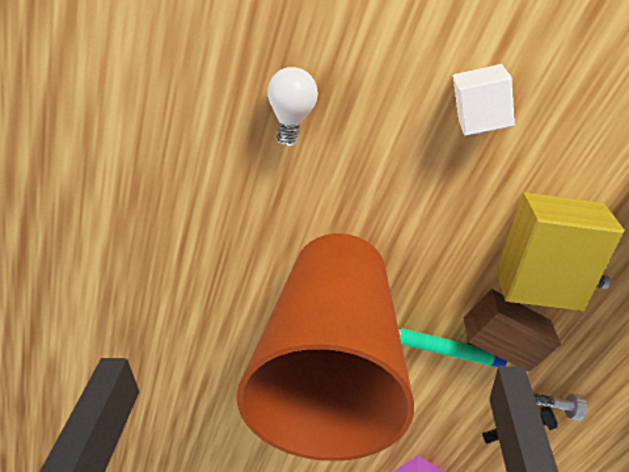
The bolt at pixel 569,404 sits 37.2cm from the camera.
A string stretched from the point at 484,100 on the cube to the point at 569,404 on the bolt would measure 26.1cm.
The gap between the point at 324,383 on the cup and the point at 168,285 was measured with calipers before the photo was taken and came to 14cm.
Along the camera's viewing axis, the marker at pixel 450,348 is 36.9cm out.
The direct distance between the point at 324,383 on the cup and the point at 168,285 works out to 14cm.
